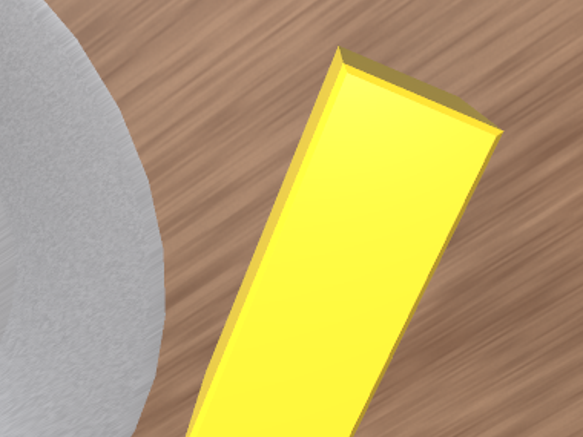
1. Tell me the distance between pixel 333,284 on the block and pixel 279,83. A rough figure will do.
6 centimetres
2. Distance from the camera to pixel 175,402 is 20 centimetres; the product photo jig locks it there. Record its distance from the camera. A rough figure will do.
20 centimetres
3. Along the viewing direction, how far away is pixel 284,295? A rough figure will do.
14 centimetres
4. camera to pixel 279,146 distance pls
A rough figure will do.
18 centimetres
